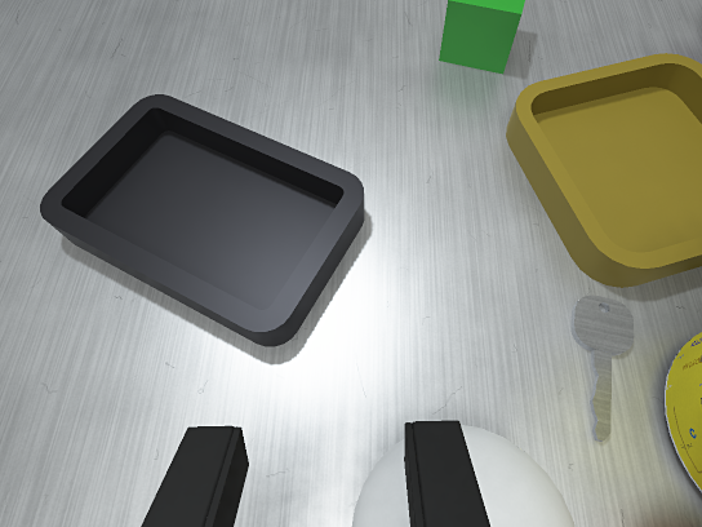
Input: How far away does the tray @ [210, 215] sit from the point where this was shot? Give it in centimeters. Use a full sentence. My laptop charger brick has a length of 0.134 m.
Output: The camera is separated from the tray @ [210, 215] by 19.9 cm.
